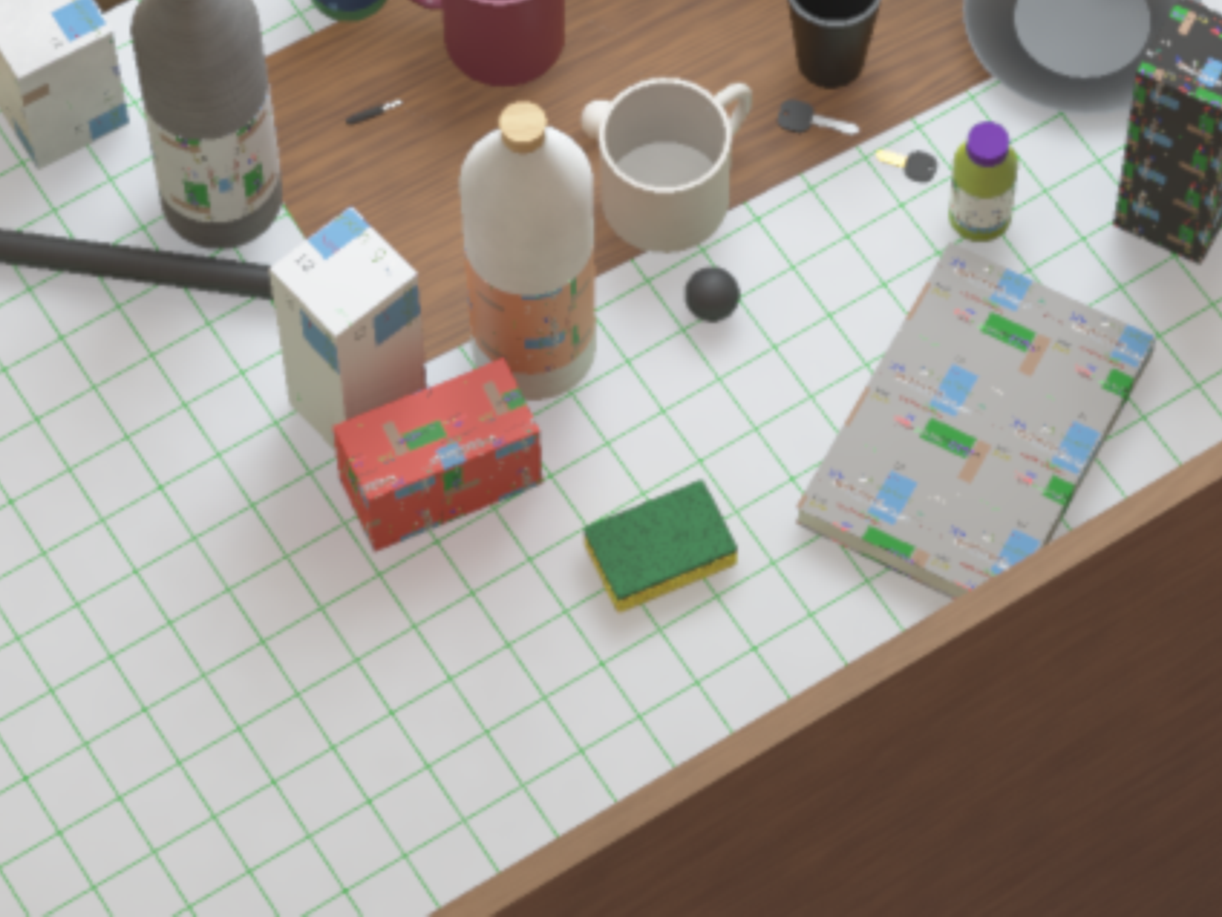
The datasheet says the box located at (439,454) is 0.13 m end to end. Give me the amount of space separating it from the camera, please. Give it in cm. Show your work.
Physical span = 13.0 cm (as stated)
Endpoints: (348, 491), (532, 416)
Span in pixels = sqrt((532 - 348)^2 + (491 - 416)^2) = 199 px
Focal length: about 5030 px
Depth = focal length * physical span / span in pixels = 5030 * 13.0 / 199 = 328.6 cm
